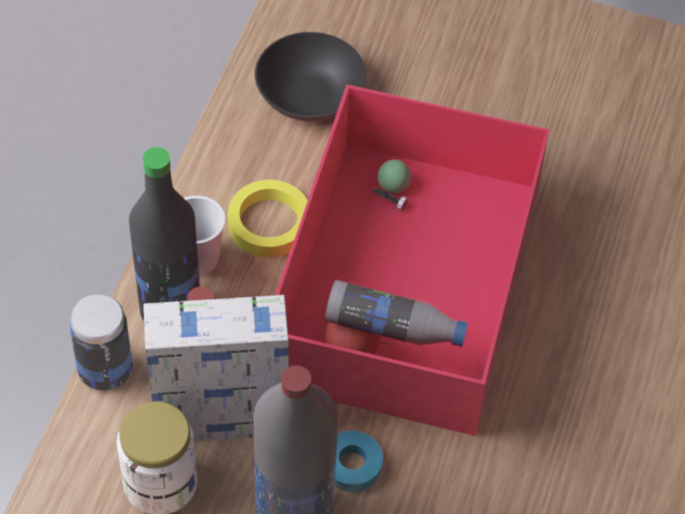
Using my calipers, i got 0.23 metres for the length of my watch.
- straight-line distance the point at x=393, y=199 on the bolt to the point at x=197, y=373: 0.44 metres
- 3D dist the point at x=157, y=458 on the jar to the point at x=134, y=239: 0.26 metres
